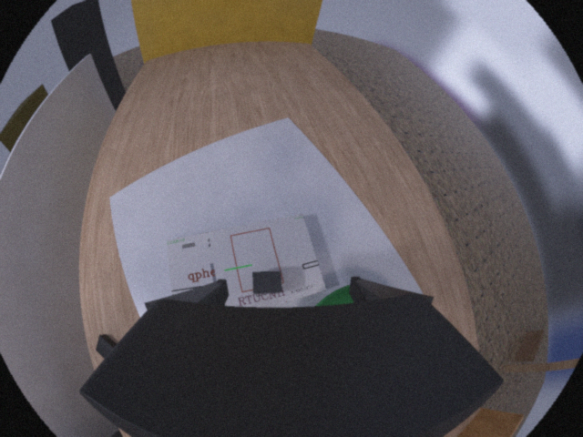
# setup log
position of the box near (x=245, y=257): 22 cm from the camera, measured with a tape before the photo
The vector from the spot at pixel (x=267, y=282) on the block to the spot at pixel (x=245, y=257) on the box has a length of 5 cm.
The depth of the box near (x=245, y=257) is 22 cm.
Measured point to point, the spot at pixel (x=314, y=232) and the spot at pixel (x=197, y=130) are 28 cm apart.
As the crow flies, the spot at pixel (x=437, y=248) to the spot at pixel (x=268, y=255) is 31 cm.
